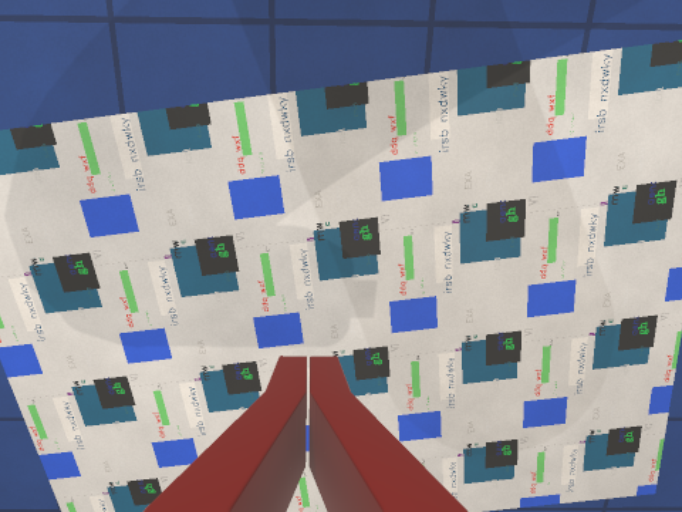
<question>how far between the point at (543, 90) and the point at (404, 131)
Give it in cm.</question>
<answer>Roughly 5.2 cm.</answer>
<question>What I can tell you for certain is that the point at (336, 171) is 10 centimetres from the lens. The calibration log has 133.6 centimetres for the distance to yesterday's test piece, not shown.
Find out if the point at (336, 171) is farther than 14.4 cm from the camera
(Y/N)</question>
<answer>N.</answer>
